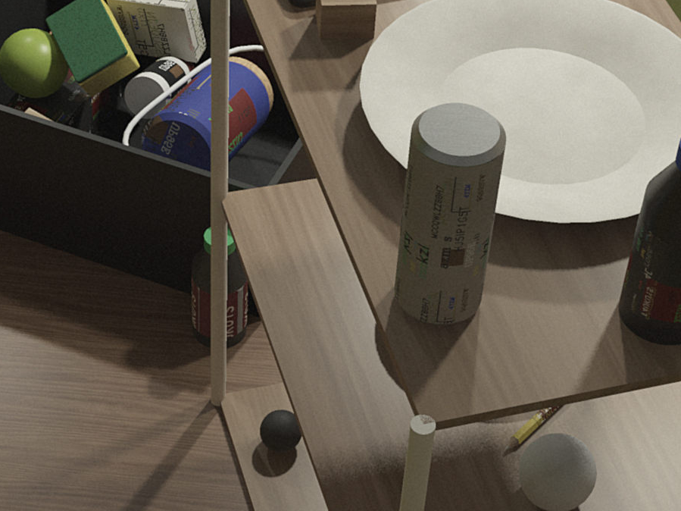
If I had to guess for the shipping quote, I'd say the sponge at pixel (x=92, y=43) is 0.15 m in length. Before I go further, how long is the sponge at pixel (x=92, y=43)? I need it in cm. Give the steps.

Distance ≈ 181.5 cm
Opposite edges: (70, 3), (113, 83)
Span in the image = √((113 − 70)² + (83 − 3)²) = 91 px
Focal length ≈ 1740 px
True span = distance × span in the image / focal length = 181.5 × 91 / 1740 = 9.5 cm
